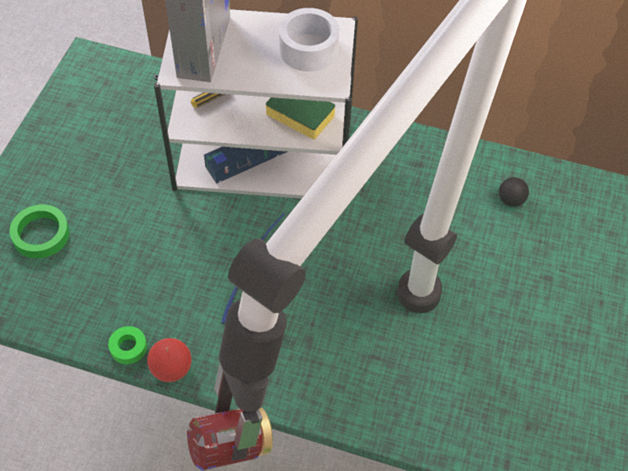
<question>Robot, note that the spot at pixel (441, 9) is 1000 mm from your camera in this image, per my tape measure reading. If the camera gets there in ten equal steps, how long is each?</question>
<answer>100 mm.</answer>
